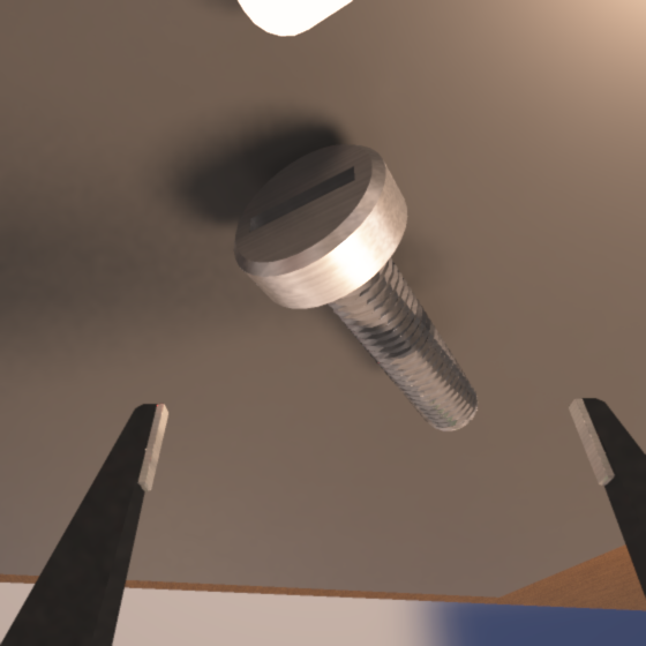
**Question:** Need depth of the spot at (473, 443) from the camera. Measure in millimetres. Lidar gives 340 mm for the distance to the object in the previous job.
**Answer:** 231 mm

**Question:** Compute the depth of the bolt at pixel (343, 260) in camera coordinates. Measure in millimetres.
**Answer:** 92 mm

